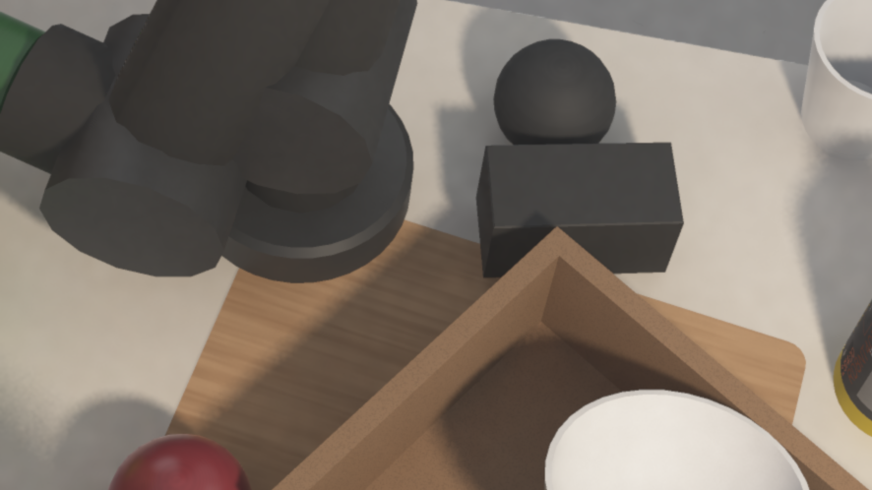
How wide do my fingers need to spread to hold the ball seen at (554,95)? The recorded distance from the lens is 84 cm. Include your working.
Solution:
Depth = 84.0 cm (as stated)
Endpoints: (494, 91), (614, 91)
Span in pixels = 614 - 494 = 120 px
Focal length ≈ 1860 px
Real span = depth × span in pixels / focal length = 84.0 × 120 / 1860 = 5.4 cm
